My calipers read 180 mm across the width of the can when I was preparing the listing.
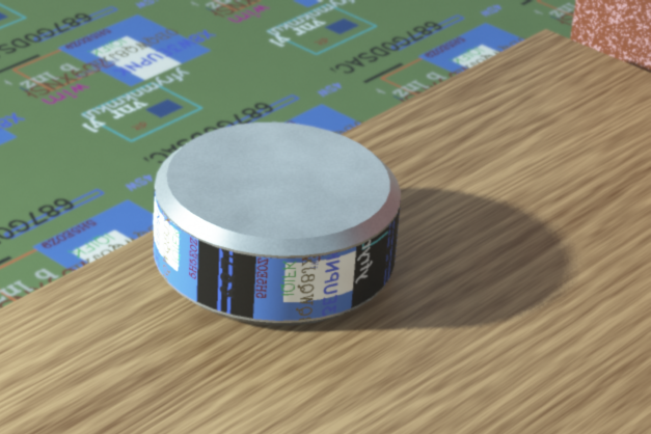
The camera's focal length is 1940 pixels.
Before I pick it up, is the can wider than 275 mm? No
